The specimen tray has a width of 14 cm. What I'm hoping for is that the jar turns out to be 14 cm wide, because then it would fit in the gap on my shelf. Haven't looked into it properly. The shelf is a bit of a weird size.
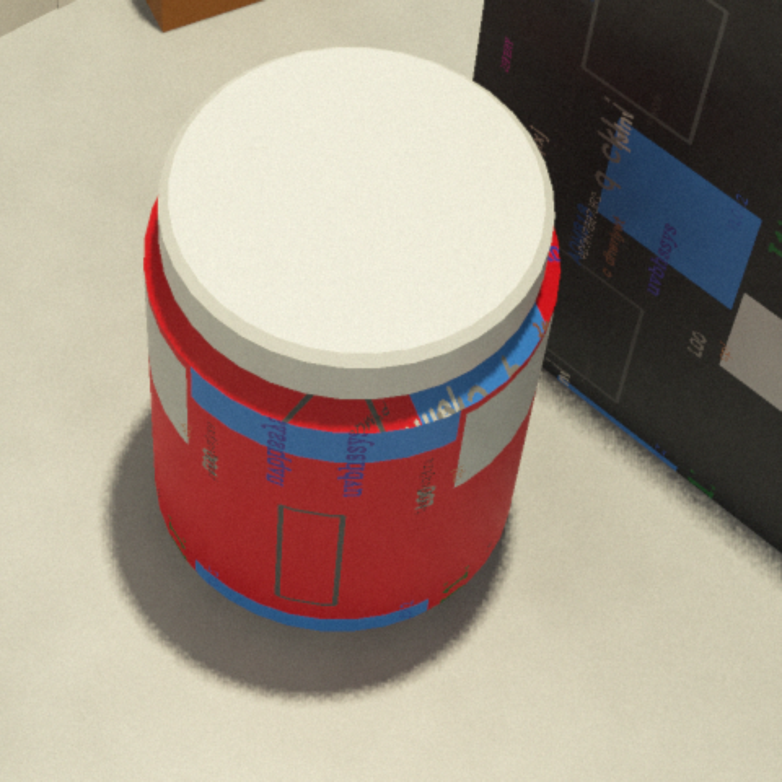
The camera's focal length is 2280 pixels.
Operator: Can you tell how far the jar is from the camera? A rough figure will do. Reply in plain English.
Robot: Roughly 42 cm from the viewpoint.
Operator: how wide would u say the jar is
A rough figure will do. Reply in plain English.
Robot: Around 8 cm across.
